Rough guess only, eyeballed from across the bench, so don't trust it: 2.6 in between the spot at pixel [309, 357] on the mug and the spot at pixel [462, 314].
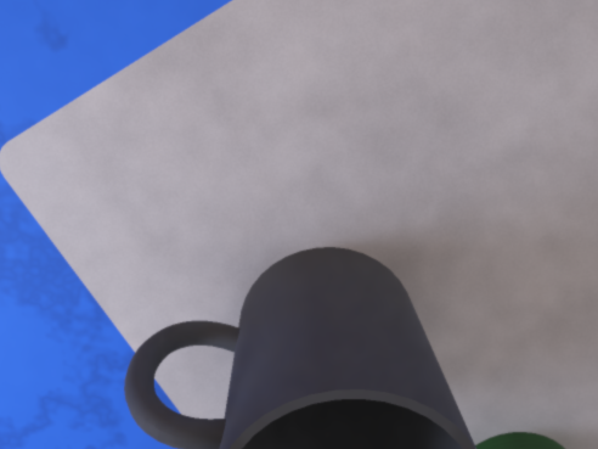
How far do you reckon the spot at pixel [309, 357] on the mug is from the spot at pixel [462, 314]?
~4.5 in

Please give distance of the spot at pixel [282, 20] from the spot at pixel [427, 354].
Roughly 5.3 in.

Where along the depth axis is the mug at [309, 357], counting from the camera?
Estimated at 6.8 in.

